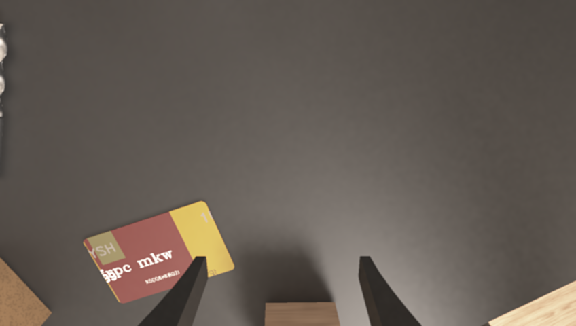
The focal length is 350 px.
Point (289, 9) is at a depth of 19 centimetres.
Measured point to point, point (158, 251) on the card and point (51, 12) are 15 centimetres apart.
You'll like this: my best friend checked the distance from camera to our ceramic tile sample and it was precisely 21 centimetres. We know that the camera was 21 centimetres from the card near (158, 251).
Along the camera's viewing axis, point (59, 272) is 21 centimetres out.
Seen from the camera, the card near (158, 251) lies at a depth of 21 centimetres.
